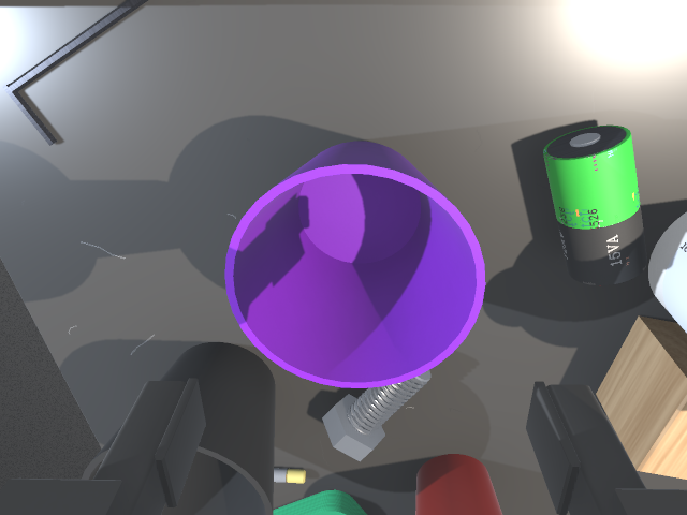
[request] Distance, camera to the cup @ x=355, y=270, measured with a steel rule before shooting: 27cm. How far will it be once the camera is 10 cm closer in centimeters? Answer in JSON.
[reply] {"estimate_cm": 17}
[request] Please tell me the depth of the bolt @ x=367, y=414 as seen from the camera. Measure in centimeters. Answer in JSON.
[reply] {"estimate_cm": 29.8}
